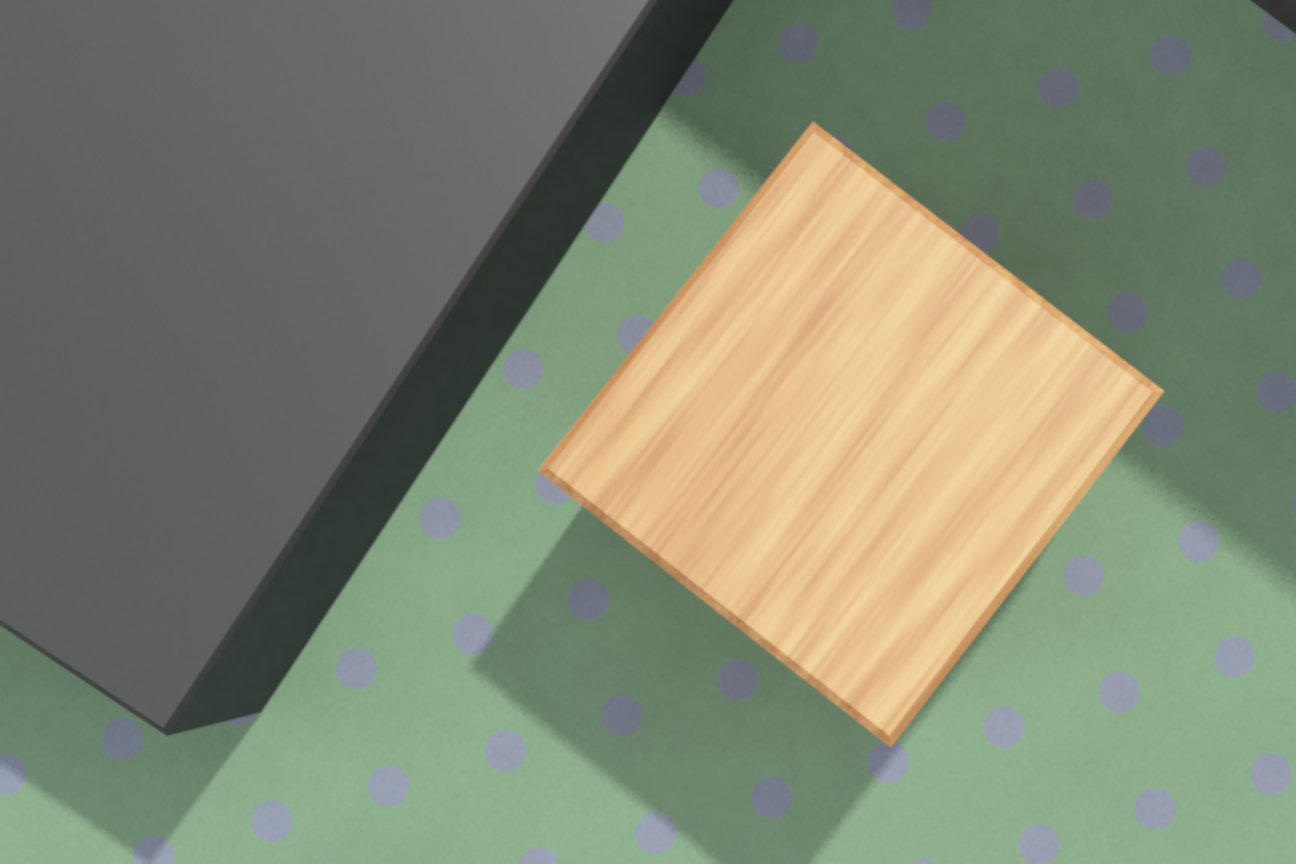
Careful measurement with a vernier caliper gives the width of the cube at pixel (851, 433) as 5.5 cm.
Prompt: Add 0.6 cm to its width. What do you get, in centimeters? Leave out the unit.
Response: 6.1

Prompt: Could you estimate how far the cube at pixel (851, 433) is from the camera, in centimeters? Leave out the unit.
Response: 28.5

